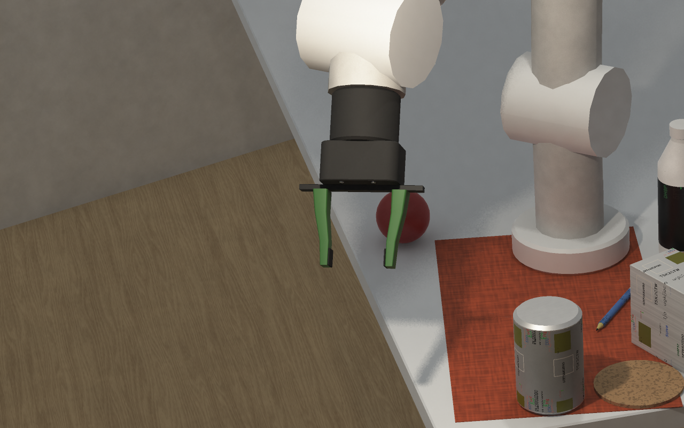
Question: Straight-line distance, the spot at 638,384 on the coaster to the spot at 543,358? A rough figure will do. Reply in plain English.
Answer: Straight-line distance, the spot at 638,384 on the coaster to the spot at 543,358: 14 centimetres.

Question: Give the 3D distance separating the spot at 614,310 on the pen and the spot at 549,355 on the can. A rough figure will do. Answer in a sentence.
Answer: Going straight from the spot at 614,310 on the pen to the spot at 549,355 on the can covers 25 centimetres.

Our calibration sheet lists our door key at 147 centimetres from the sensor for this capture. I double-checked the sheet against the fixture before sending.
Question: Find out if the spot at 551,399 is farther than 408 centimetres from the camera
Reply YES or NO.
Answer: NO

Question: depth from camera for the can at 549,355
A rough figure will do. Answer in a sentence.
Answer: Relative to the camera, the can at 549,355 sits at a depth of 263 centimetres.

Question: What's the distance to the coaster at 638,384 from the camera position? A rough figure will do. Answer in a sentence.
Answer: The range from the camera to the coaster at 638,384 is 271 centimetres.

